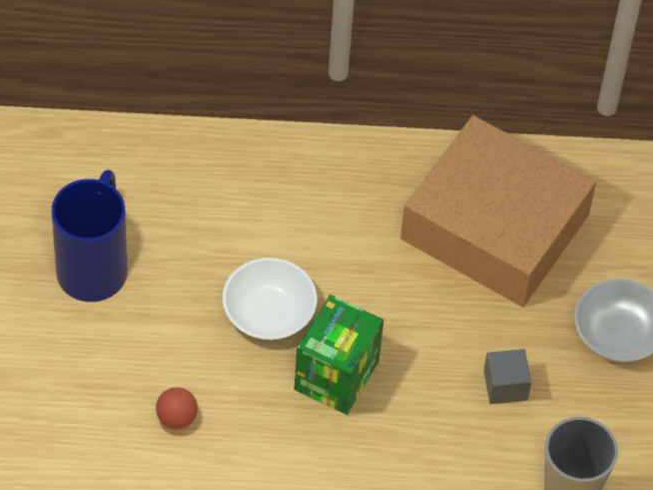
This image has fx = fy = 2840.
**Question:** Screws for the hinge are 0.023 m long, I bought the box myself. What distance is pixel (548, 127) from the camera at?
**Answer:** About 3.97 m.

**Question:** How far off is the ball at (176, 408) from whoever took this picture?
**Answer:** About 2.66 m.

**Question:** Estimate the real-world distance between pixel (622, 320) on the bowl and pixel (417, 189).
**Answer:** About 0.24 m.

